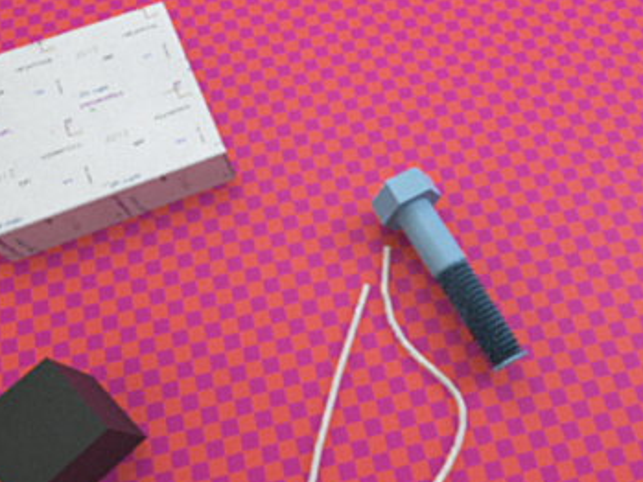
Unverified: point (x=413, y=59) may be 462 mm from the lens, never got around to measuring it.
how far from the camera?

357 mm

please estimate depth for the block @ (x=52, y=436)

232 mm

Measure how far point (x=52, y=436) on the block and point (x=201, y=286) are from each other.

102 mm

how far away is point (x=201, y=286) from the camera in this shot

303 mm

